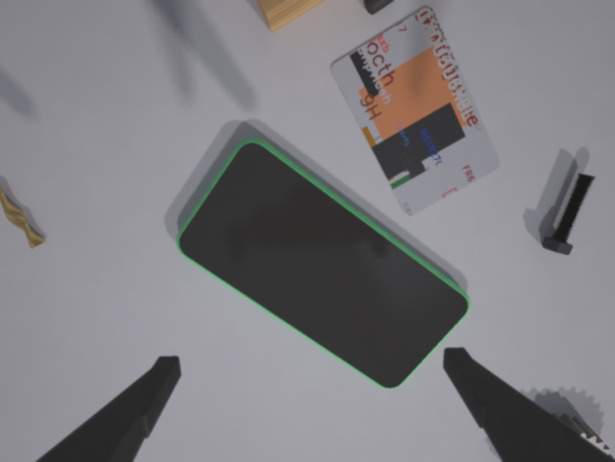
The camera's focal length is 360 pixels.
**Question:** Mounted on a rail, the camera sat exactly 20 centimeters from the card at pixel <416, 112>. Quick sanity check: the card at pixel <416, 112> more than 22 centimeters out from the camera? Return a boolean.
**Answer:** false

